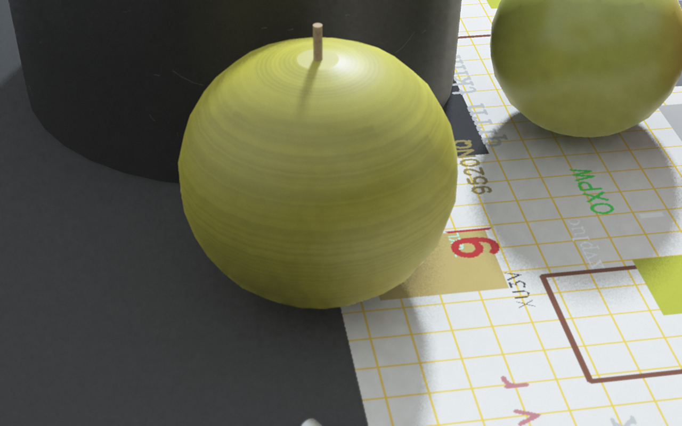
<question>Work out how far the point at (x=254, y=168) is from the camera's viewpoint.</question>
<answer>30.7 cm</answer>
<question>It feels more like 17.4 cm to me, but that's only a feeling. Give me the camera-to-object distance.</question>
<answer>30.7 cm</answer>
